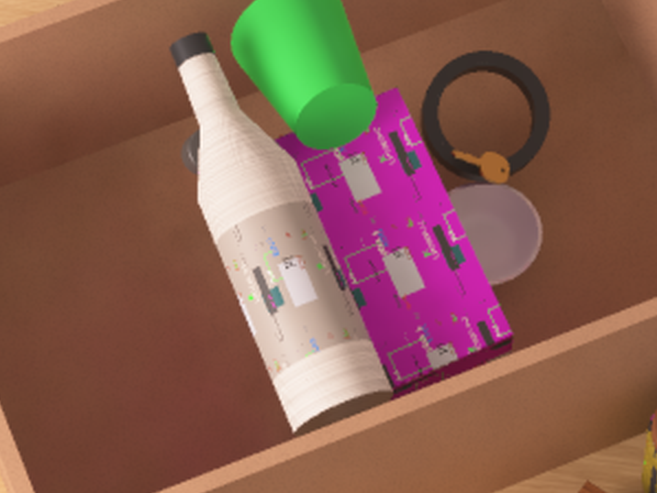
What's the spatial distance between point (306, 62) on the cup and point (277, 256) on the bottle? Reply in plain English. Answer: 0.5 ft or so.
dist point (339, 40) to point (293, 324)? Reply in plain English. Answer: Somewhere around 0.8 ft.
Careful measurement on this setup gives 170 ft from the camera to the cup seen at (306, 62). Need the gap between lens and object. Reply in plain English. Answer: Roughly 8.1 ft. The 170 ft figure must have the wrong number or unit.
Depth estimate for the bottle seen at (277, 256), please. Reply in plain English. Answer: It's roughly 7.8 ft from the lens.
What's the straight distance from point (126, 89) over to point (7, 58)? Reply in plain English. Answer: It comes to 0.5 ft.
